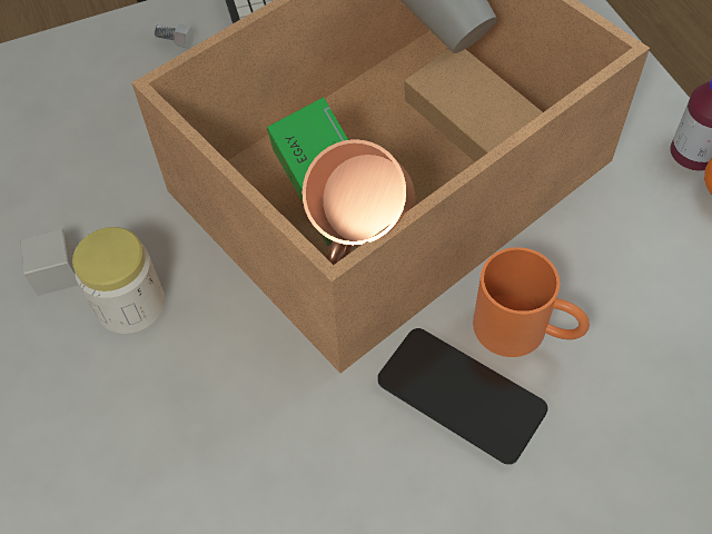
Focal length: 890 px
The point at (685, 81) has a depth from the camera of 199.7 cm.
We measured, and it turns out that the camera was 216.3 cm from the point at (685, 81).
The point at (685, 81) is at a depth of 216.3 cm.
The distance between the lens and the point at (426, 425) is 90.6 cm.
